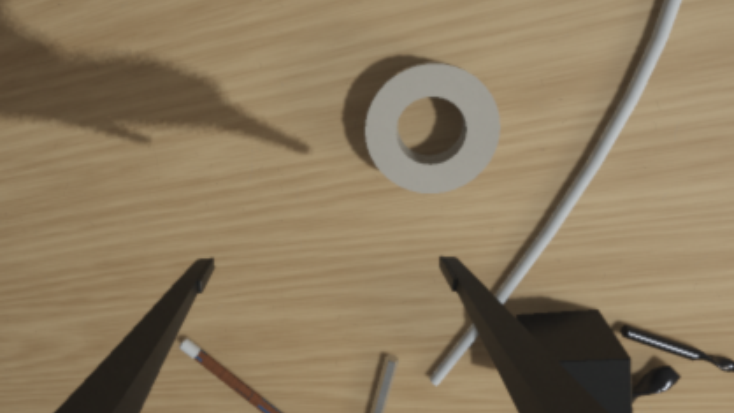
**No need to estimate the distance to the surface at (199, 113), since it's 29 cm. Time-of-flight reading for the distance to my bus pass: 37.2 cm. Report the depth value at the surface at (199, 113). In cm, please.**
29

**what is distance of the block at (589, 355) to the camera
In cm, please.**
26.9

